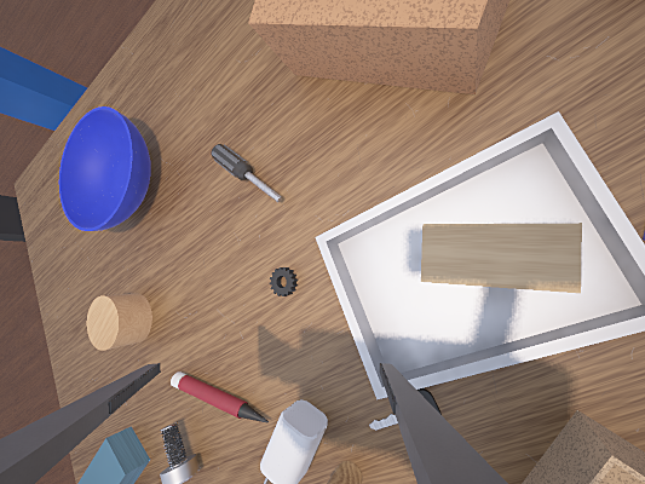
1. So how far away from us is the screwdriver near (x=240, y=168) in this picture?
264mm.
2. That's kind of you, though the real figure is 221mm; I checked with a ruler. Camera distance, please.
221mm.
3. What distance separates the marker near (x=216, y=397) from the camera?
219mm.
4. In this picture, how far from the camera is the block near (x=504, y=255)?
123mm.
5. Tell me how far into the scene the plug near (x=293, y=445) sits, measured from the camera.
168mm.
